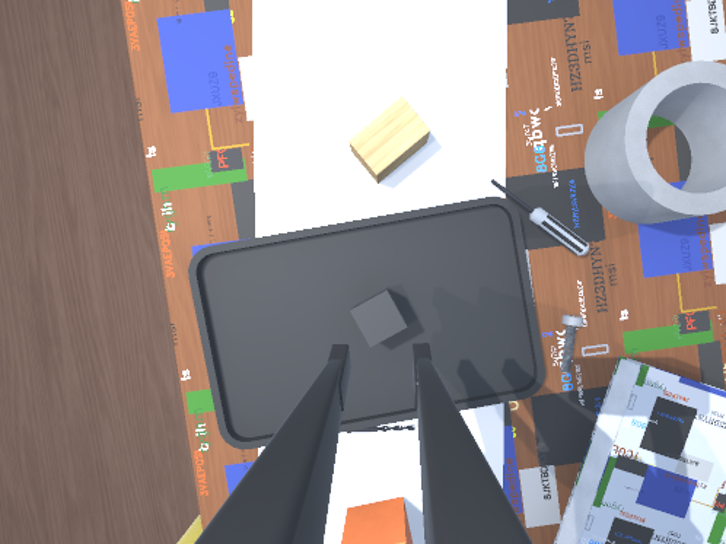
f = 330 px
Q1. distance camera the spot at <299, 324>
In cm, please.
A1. Somewhere near 28 centimetres.

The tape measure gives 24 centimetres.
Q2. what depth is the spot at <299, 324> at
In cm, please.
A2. You said it's 24 centimetres.

